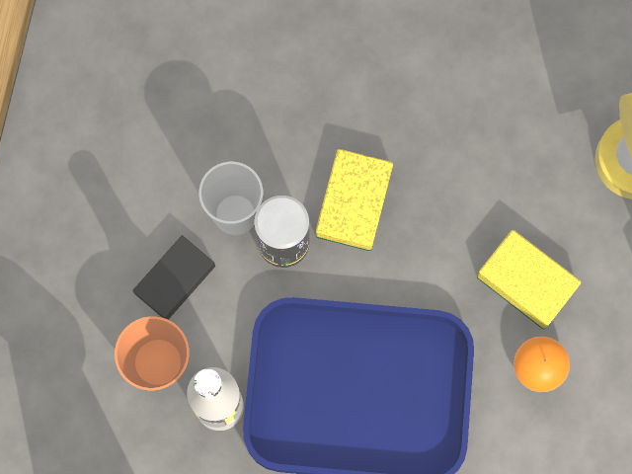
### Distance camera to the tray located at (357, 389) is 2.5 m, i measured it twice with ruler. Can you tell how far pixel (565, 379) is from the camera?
The range from the camera to pixel (565, 379) is 2.46 m.

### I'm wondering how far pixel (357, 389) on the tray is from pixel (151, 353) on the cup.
Taking depth into account, pixel (151, 353) on the cup and pixel (357, 389) on the tray are 0.33 m apart.

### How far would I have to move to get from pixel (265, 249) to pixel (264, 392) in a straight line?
From pixel (265, 249) to pixel (264, 392) it is 0.23 m.

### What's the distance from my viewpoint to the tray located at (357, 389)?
Measured from the camera, the tray located at (357, 389) is 2.5 m away.

